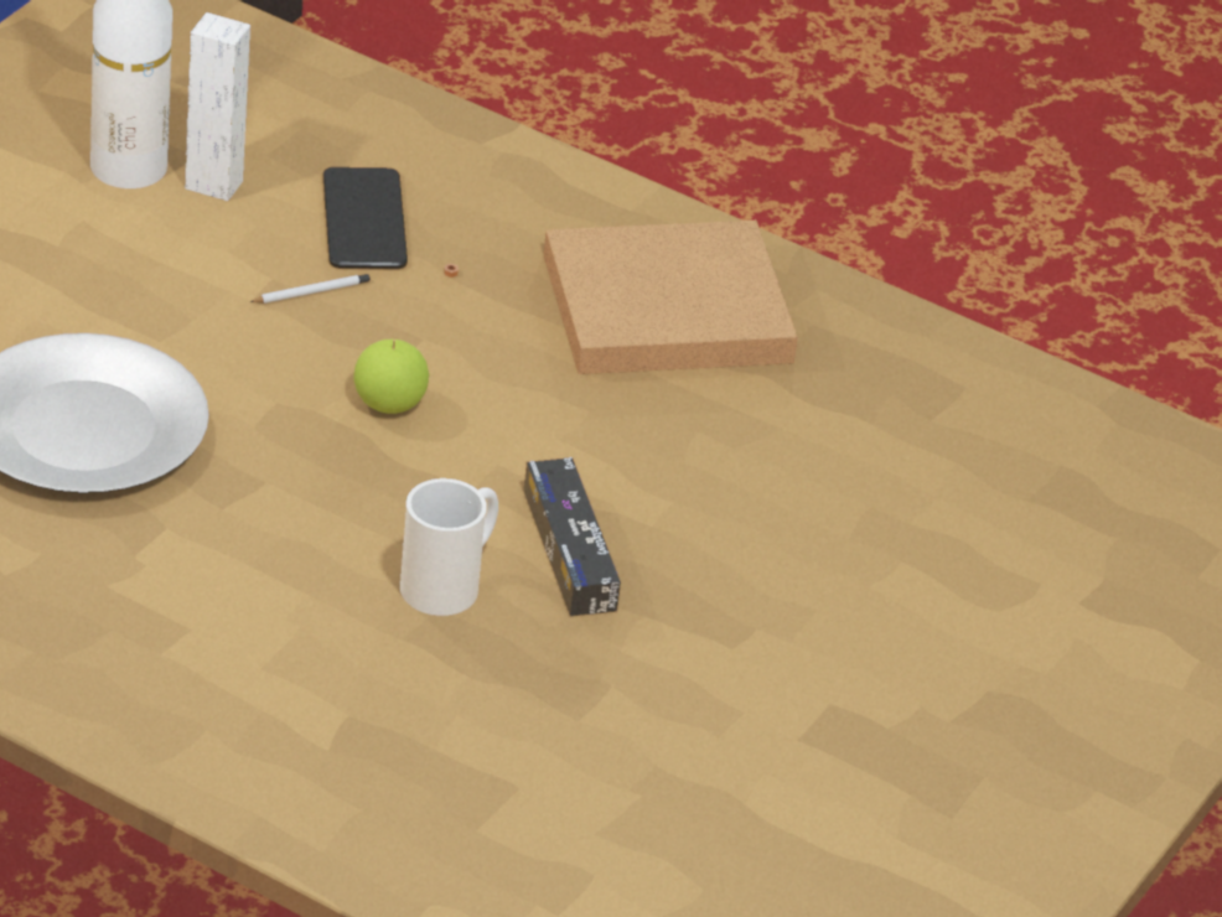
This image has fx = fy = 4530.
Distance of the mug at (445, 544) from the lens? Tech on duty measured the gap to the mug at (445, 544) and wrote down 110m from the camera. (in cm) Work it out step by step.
110m can't be right, so I'll go by the picture.
True size ≈ 6.9 cm
Opposite edges: (404, 537), (480, 556)
Apparent size = √((480 − 404)² + (556 − 537)²) = 78 px
Depth = focal length × true size / apparent size = 4530 × 6.9 / 78 = 400.7 cm
